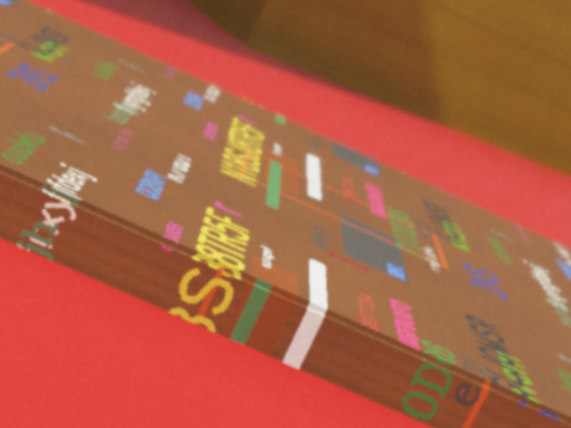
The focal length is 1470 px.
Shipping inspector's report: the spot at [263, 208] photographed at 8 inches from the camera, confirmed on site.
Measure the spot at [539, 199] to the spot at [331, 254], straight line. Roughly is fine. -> 9 inches
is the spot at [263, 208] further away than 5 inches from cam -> Yes
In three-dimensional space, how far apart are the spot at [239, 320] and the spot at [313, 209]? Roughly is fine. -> 2 inches
